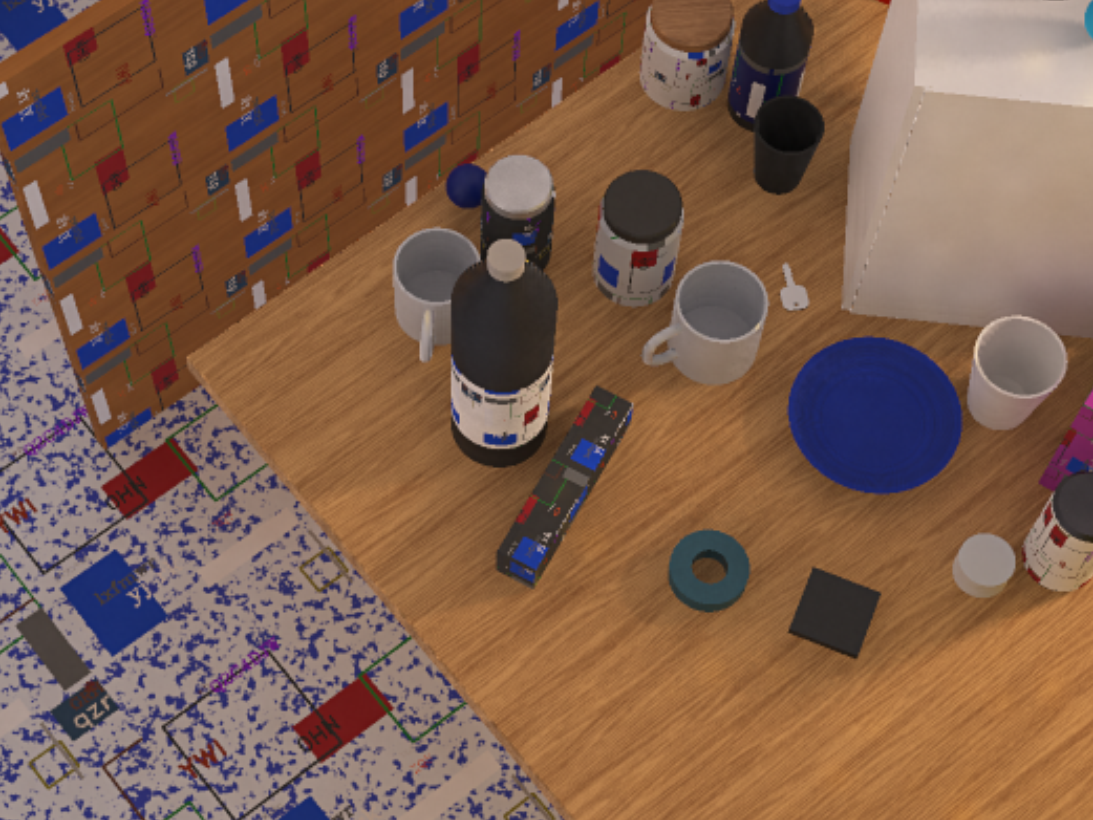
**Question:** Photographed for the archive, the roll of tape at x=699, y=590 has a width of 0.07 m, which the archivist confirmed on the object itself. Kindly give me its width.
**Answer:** 0.07 m

